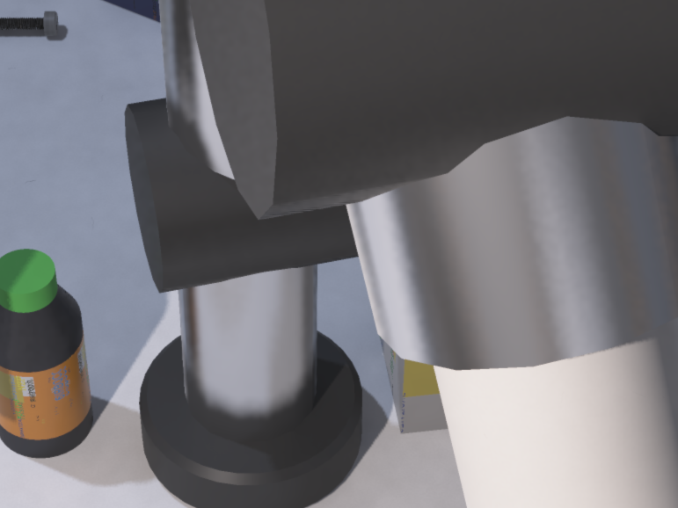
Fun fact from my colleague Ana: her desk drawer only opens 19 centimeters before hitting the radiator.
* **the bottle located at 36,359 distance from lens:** 98.3 centimeters.
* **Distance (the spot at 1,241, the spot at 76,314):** 16.5 centimeters.
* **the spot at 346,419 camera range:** 101.2 centimeters.
